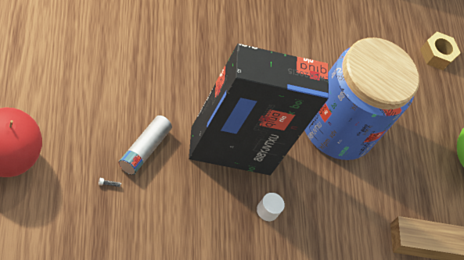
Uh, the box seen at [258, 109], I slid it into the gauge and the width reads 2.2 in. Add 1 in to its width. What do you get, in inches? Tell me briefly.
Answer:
Going by the figure you gave, it's 3.2 in.
